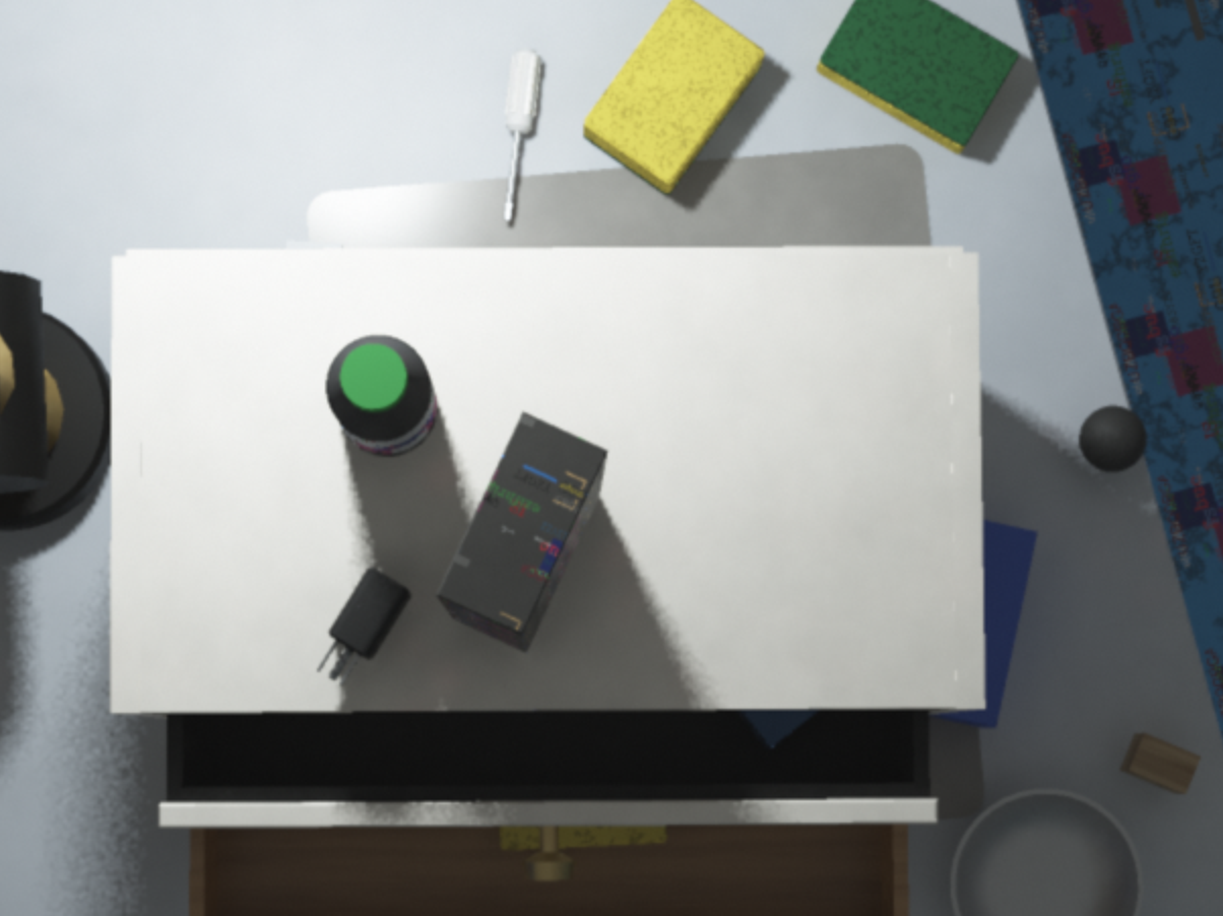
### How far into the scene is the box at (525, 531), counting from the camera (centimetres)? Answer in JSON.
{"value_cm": 112.1}

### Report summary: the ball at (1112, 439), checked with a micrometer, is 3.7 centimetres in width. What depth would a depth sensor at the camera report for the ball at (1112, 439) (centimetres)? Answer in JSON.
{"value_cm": 148.6}

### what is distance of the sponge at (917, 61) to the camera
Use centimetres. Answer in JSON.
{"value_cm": 151.1}

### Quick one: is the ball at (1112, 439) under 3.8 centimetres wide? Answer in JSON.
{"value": true}

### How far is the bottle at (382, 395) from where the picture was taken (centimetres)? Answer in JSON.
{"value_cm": 115.6}

